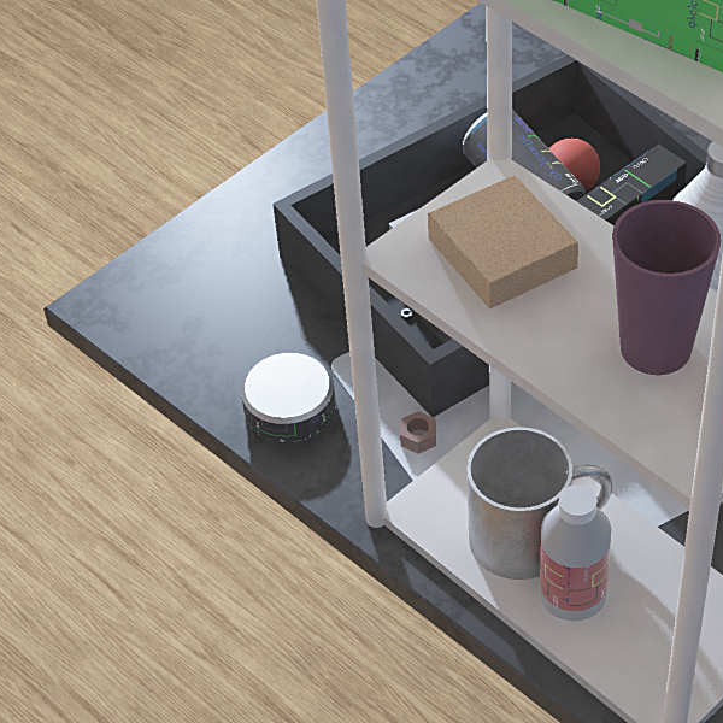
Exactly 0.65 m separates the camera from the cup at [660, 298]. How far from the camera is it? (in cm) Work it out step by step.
Depth ~ 65.0 cm (given)
There's nothing to calculate: the depth is 65.0 cm.
